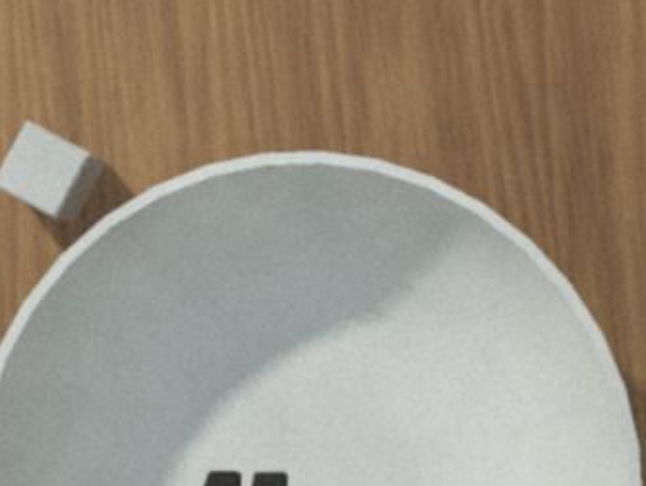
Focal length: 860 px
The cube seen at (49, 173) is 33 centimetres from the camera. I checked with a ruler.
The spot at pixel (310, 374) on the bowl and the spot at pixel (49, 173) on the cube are 13 centimetres apart.
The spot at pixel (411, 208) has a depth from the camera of 32 centimetres.
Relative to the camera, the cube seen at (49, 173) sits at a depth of 33 centimetres.
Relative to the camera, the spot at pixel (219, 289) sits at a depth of 34 centimetres.
